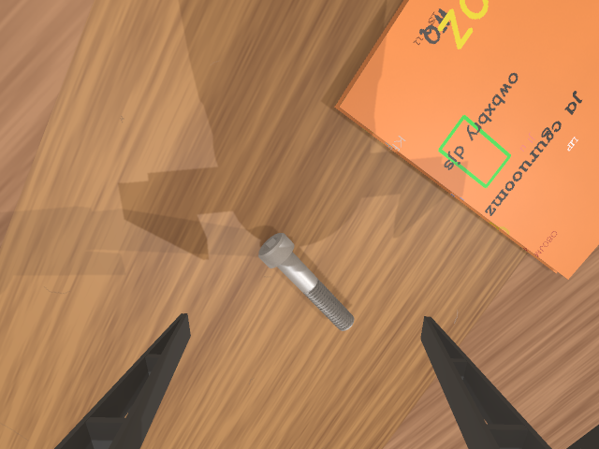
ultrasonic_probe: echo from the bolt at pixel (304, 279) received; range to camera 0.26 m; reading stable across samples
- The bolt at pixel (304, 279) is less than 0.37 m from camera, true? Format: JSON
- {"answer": true}
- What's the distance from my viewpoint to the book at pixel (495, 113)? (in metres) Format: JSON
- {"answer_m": 0.251}
